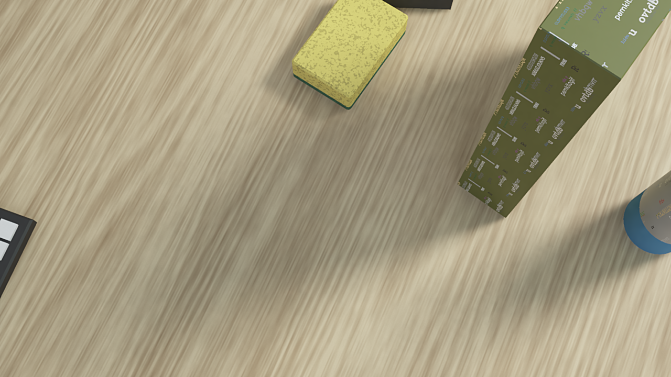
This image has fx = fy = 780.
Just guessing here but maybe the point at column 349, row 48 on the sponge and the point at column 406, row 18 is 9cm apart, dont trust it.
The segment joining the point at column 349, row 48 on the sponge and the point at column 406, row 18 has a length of 6cm.
